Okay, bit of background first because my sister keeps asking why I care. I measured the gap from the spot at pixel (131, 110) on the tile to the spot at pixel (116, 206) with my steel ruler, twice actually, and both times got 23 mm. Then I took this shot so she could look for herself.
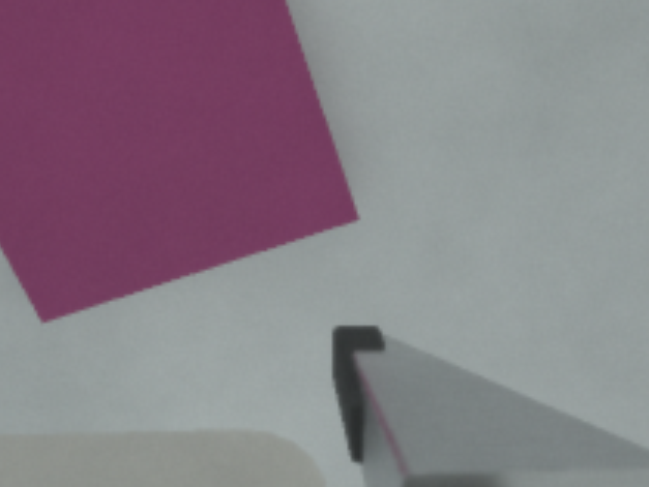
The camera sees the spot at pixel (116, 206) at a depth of 212 mm.
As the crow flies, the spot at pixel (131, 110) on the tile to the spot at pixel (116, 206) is 23 mm.
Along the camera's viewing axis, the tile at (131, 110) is 201 mm out.
